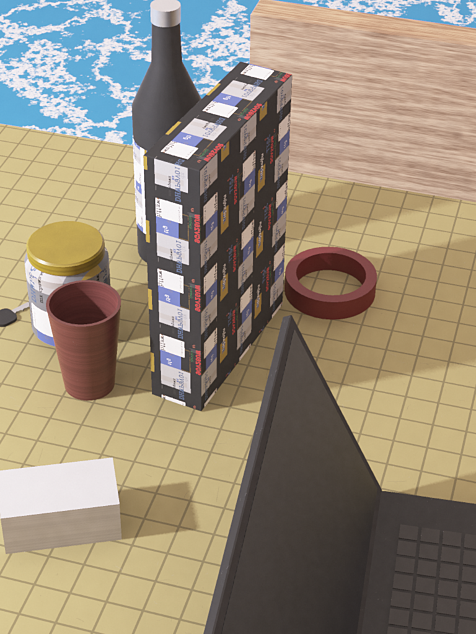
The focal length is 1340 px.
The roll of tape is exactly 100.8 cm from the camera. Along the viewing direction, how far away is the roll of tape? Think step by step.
Distance from the camera: about 100.8 cm (as stated)
No estimate is needed, so the answer is 100.8 cm.
